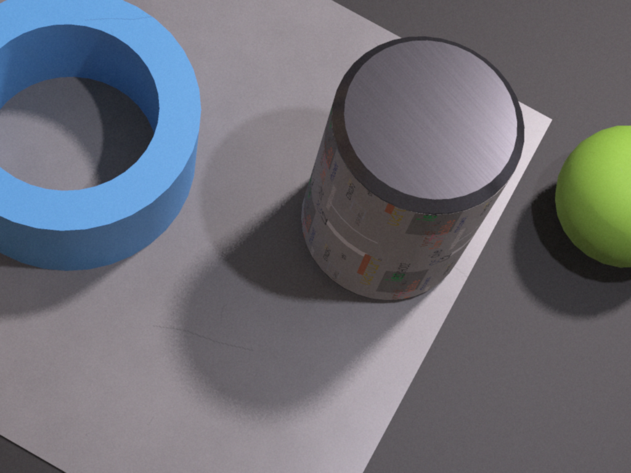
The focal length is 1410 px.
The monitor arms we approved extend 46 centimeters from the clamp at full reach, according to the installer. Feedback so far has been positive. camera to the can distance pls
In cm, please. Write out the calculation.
True size ≈ 7.2 cm
Opposite edges: (321, 142), (498, 196)
Apparent size = √((498 - 321)² + (196 - 142)²) = 185 px
Distance from the camera = focal length · true size / apparent size = 1410 · 7.2 / 185 = 54.9 cm
